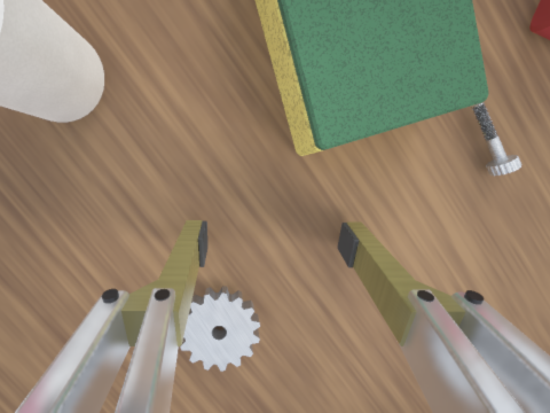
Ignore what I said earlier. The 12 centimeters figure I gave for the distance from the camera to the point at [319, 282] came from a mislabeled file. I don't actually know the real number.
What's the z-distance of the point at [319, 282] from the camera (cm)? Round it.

15 centimeters

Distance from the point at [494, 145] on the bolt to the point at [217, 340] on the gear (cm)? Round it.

16 centimeters

